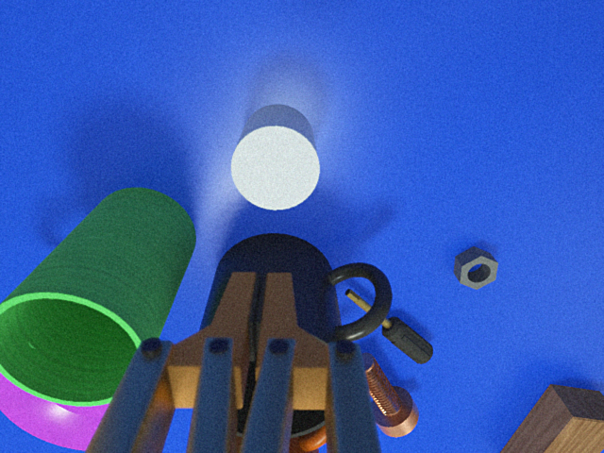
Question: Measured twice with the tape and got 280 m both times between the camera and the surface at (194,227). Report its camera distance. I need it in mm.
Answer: Roughly 279 mm. The 280 m figure must have the wrong number or unit.

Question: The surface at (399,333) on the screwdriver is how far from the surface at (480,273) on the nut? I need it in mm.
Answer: 75 mm

